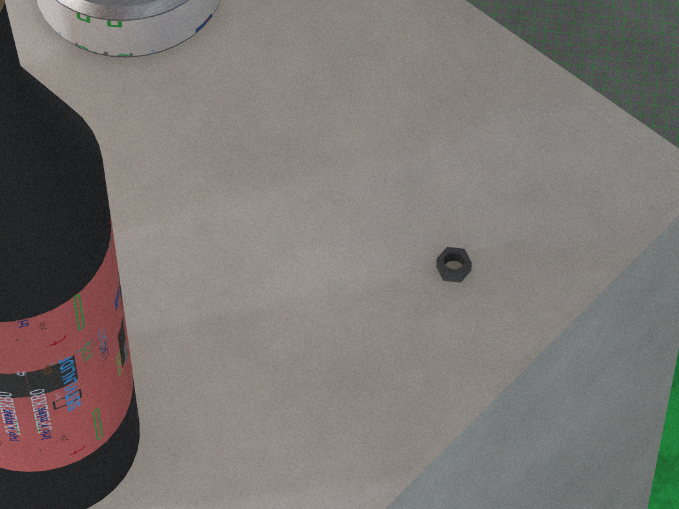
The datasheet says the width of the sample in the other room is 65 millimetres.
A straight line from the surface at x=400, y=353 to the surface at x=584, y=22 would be 1771 millimetres long.
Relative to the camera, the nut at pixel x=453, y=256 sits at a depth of 1128 millimetres.
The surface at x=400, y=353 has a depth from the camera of 1106 millimetres.
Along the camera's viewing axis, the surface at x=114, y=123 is 1170 millimetres out.
